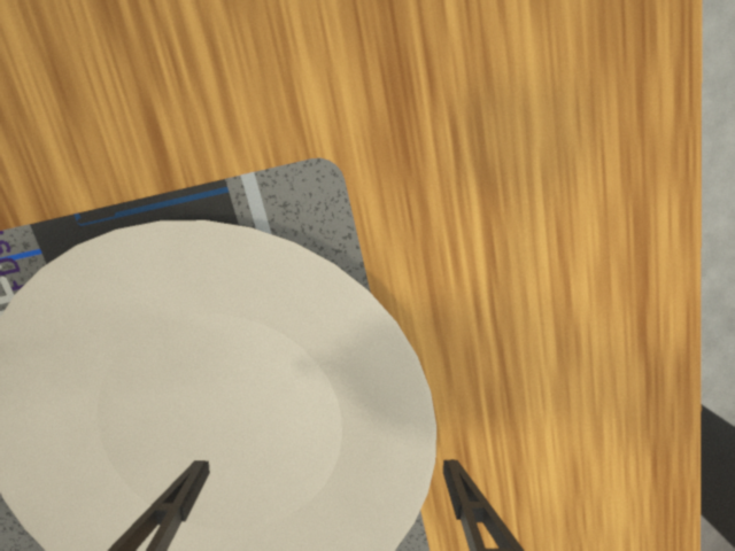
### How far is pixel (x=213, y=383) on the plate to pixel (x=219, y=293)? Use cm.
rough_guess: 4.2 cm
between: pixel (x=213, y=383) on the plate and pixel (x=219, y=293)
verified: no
5.6 cm

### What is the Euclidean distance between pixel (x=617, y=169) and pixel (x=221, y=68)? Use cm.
20.4 cm

